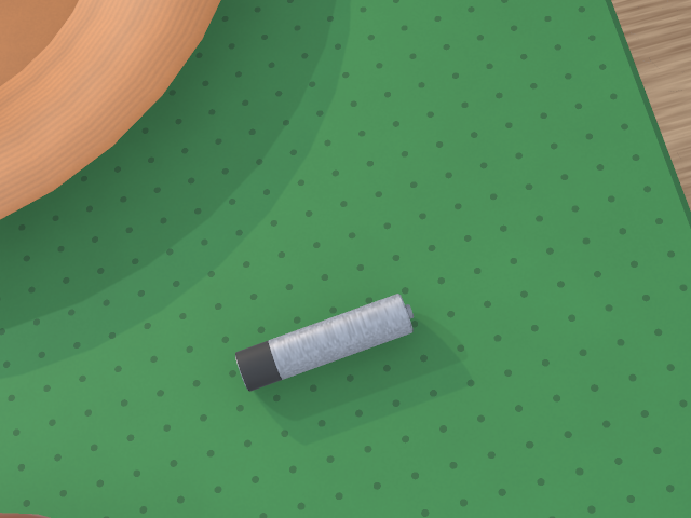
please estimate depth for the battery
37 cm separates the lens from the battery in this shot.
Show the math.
Distance ≈ 37.0 cm (as stated)
There's nothing to calculate: the depth is 37.0 cm.
